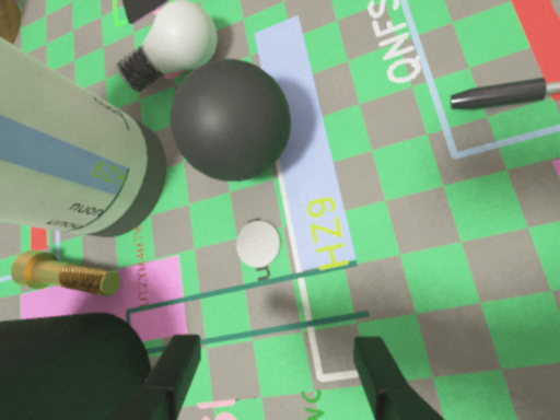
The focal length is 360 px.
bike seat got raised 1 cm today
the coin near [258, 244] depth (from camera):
15 cm
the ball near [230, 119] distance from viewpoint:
12 cm
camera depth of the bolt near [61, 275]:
17 cm
